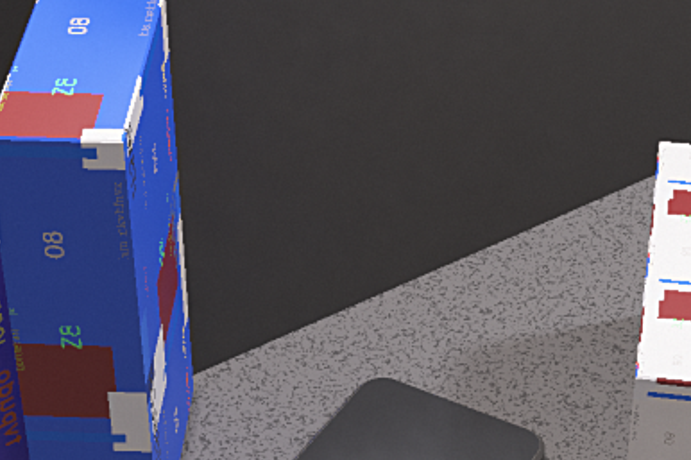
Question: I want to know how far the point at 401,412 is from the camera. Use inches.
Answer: 29.1

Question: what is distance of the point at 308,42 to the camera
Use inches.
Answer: 28.3

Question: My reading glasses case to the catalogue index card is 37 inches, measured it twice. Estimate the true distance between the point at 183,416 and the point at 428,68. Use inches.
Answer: 6.3

